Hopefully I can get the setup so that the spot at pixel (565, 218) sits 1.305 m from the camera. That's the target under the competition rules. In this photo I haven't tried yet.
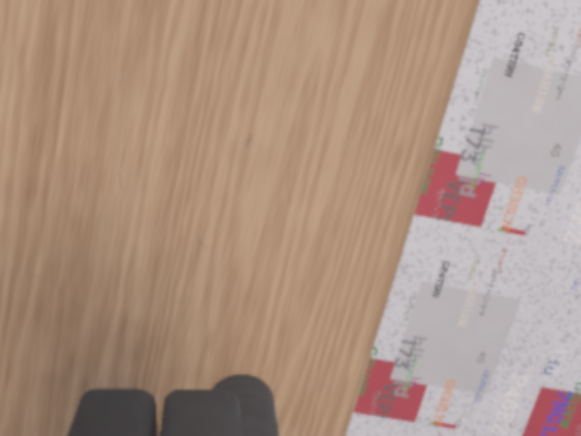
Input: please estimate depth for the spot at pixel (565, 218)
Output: 1.073 m
